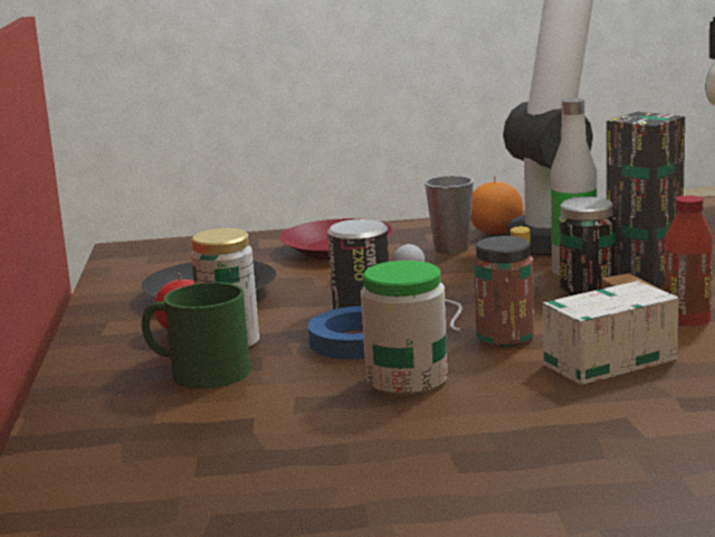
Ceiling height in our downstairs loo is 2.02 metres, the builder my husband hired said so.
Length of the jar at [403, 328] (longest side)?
0.14 metres
